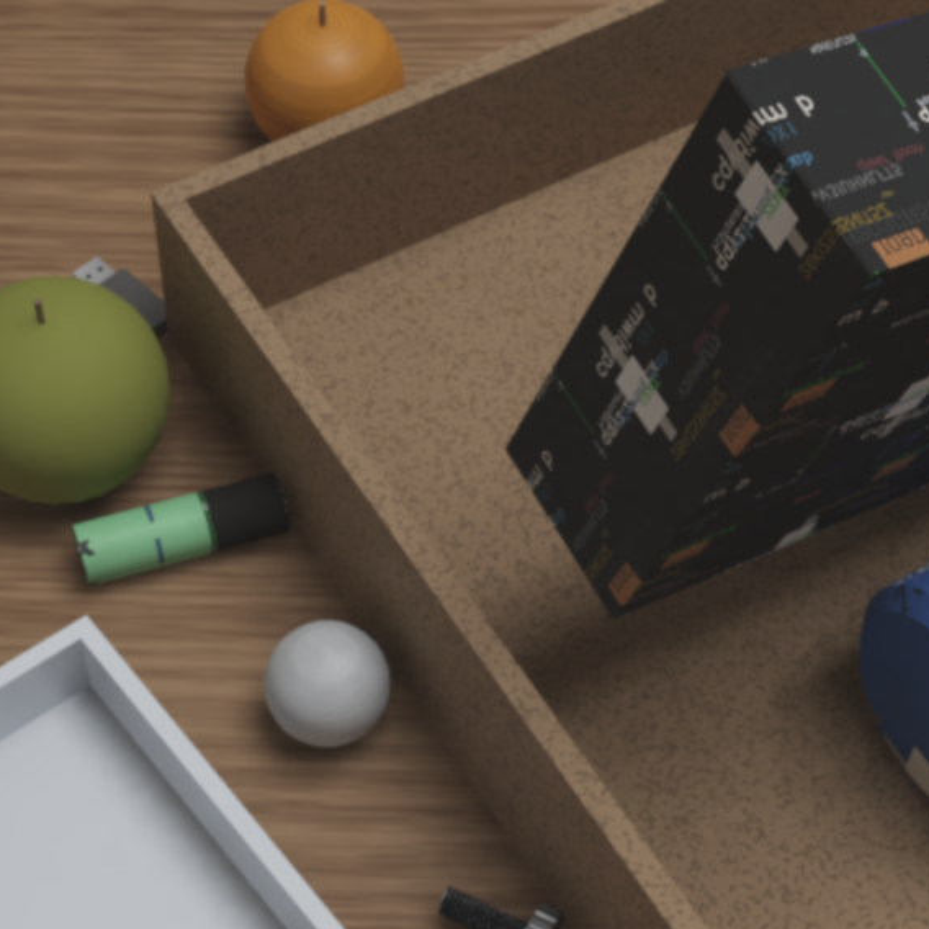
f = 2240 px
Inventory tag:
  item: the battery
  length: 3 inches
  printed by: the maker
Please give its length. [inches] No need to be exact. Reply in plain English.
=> 3 inches end to end.
